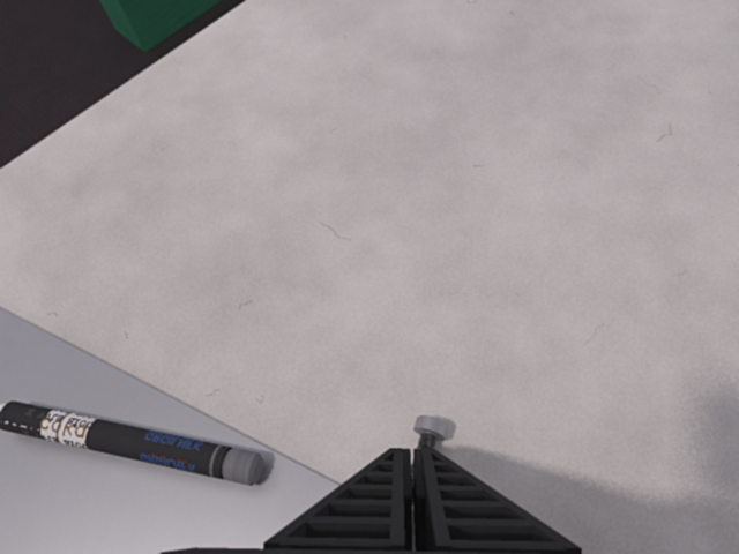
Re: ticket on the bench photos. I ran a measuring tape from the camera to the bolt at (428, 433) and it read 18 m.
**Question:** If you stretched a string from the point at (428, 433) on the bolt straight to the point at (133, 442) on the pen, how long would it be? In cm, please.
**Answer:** about 8 cm

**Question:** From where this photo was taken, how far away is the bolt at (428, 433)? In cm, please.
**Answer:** Roughly 18 cm. The 18 m figure must have the wrong number or unit.

